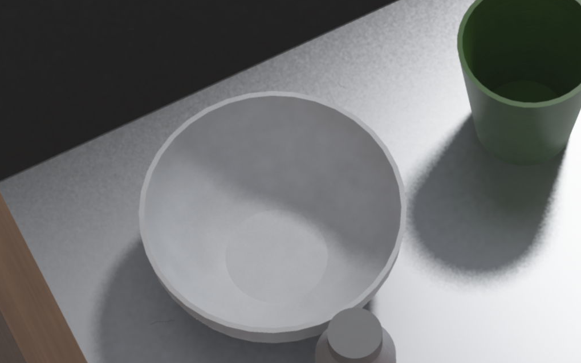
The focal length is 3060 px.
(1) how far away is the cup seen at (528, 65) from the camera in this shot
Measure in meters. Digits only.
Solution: 1.81
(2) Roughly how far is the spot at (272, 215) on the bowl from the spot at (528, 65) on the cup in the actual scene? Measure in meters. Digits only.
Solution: 0.18
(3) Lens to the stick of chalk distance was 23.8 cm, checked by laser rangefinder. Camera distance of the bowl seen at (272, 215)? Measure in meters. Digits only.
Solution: 1.79
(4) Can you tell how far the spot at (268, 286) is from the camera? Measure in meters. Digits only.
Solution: 1.77
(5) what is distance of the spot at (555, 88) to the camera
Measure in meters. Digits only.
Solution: 1.82
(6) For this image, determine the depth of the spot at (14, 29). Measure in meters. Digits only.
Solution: 2.01
